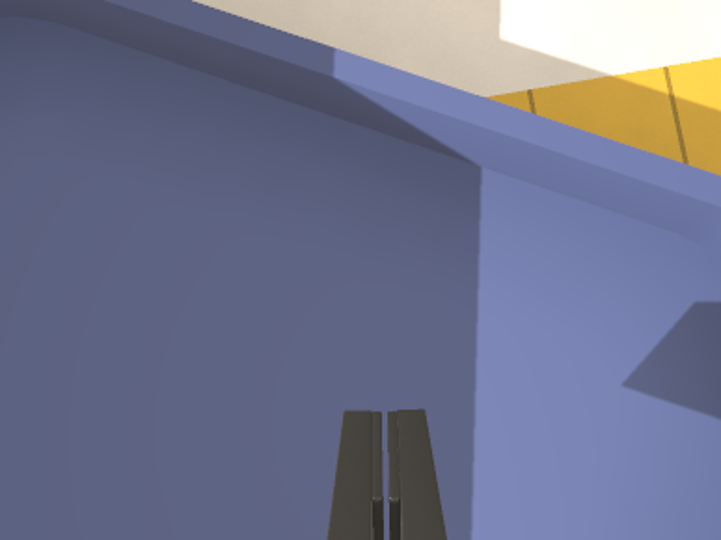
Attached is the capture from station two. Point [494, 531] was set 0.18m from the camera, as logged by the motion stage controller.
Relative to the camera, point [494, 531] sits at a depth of 0.18m.
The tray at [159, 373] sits 0.195m from the camera.
